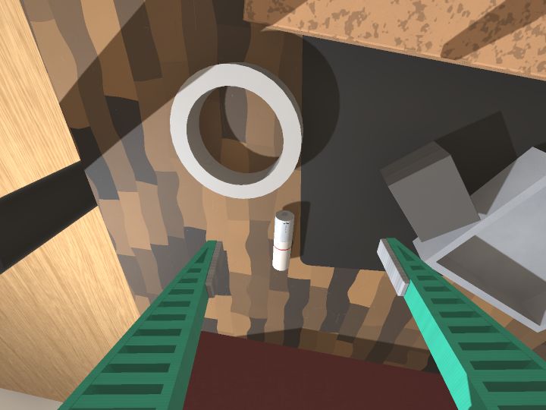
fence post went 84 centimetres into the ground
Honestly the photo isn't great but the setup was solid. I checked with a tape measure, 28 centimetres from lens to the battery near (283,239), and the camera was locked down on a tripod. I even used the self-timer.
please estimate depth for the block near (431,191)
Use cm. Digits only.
20.9

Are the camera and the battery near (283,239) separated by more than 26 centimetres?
yes

